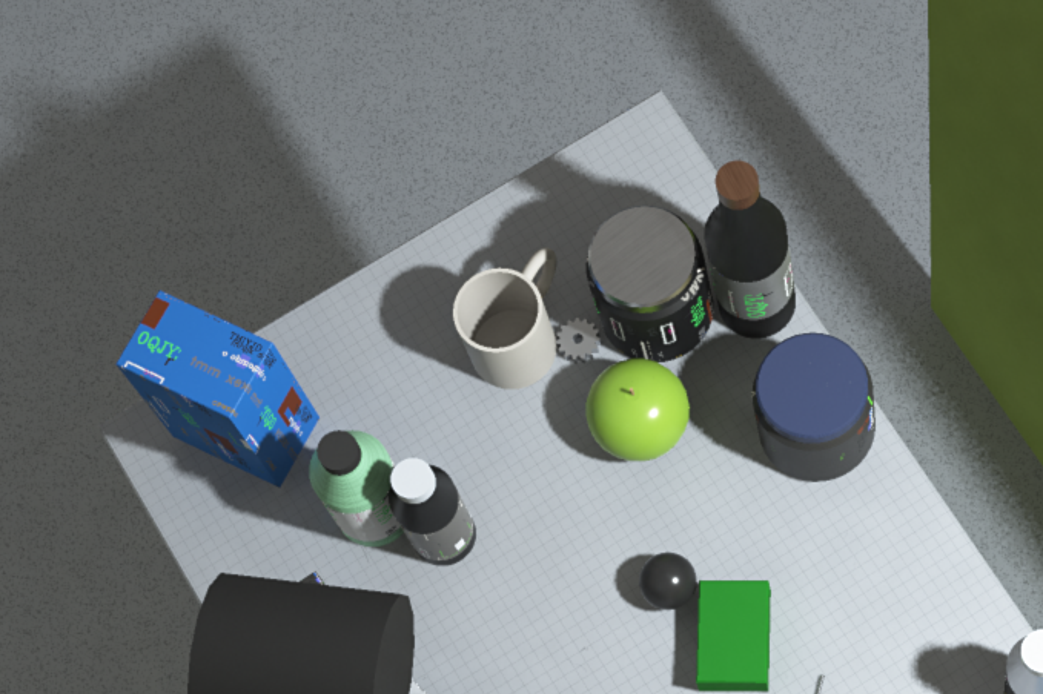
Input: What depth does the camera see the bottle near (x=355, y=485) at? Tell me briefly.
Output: 6.7 feet, roughly.
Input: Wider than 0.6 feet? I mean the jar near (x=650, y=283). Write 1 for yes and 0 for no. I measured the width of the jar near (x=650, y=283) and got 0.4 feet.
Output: 0.
